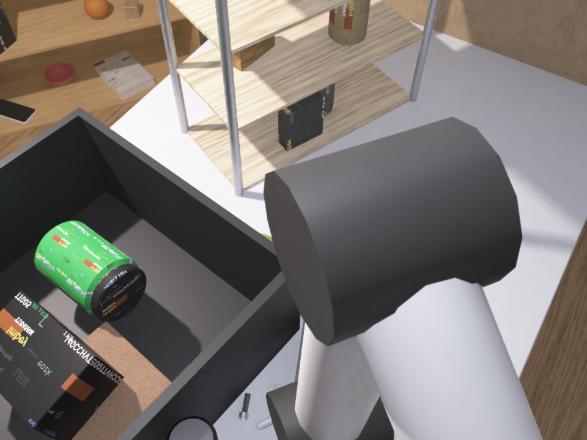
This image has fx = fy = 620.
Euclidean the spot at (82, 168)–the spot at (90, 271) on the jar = 9 inches
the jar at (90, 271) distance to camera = 29 inches
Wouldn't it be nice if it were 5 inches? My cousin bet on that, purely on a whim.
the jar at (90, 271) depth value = 29 inches
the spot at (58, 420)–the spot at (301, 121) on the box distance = 23 inches
